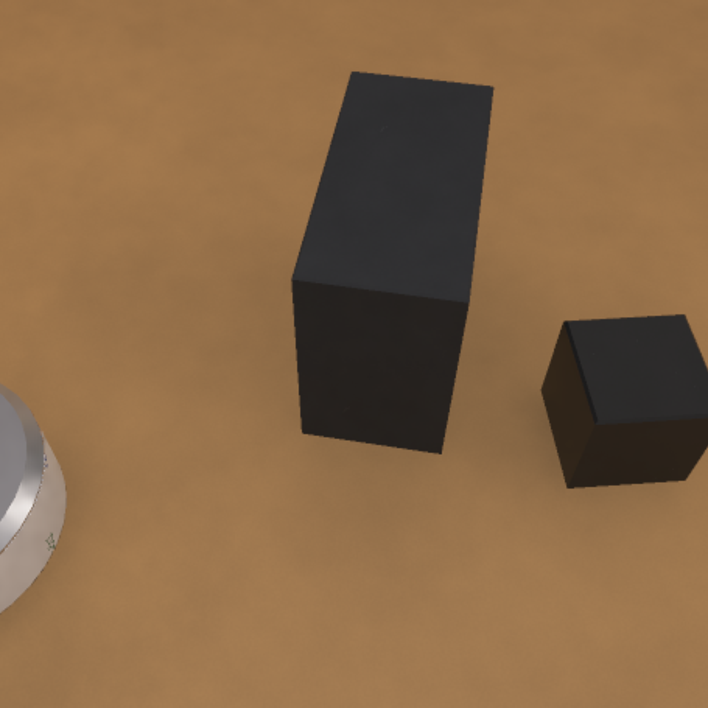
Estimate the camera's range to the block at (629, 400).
Depth: 26cm.
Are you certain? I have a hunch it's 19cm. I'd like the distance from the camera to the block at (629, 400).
The block at (629, 400) sits about 26cm away.
